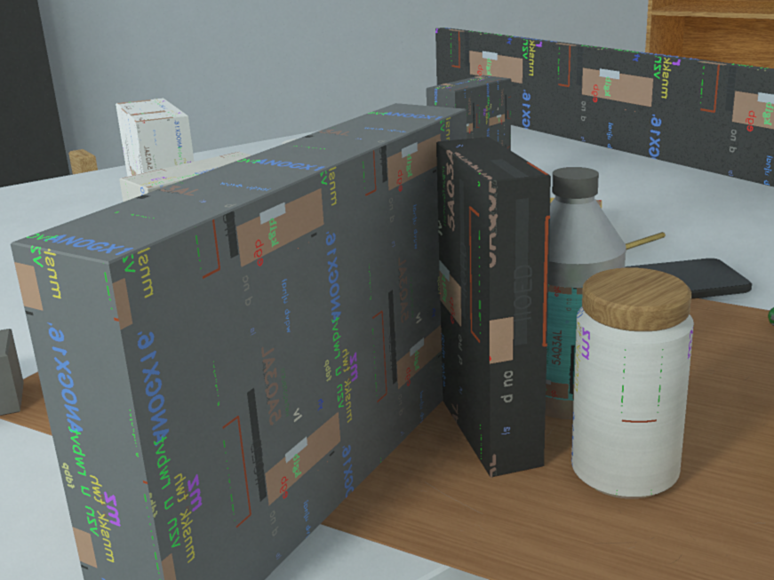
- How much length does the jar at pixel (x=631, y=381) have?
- 5.2 in end to end.
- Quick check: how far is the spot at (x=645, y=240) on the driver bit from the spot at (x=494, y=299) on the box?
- Roughly 18.2 in.
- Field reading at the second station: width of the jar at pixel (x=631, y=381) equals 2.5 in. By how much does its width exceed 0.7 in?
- That would be 1.8 in.
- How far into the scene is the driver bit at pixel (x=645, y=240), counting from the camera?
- 36.5 in.
